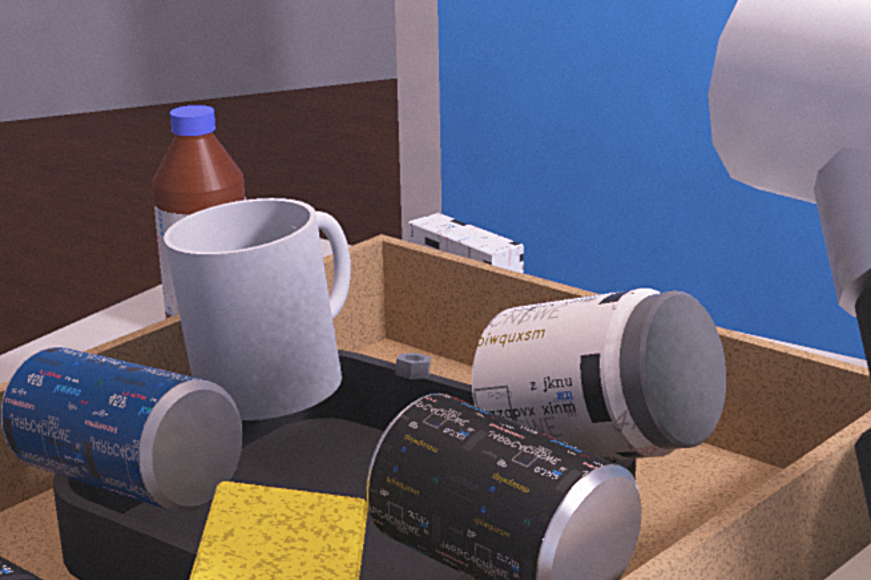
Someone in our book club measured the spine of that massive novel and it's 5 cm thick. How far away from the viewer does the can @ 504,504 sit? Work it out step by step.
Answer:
Physical size ≈ 7.1 cm
Edge pixels: (468, 575), (537, 433)
Size in pixels = √((537 − 468)² + (575 − 433)²) = 158 px
Focal length ≈ 1650 px
Distance from the camera = focal length × physical size / size in pixels = 1650 × 7.1 / 158 = 74.1 cm
